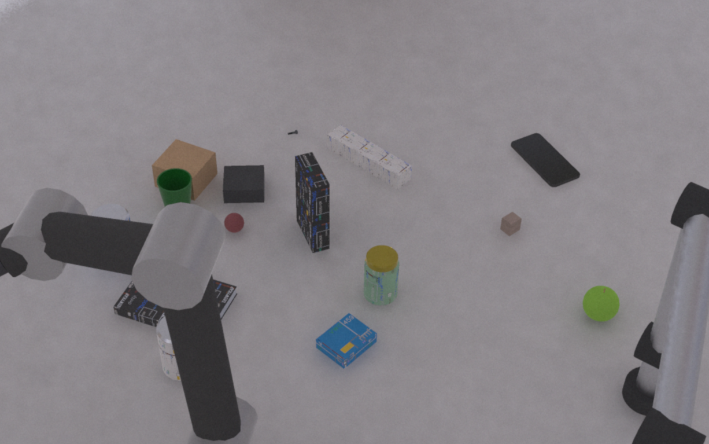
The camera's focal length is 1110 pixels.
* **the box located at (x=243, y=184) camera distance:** 2.3 metres
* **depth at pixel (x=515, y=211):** 2.3 metres
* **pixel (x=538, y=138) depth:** 2.4 metres
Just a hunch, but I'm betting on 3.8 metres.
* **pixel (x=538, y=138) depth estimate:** 2.4 metres
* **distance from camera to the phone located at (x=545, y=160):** 2.4 metres
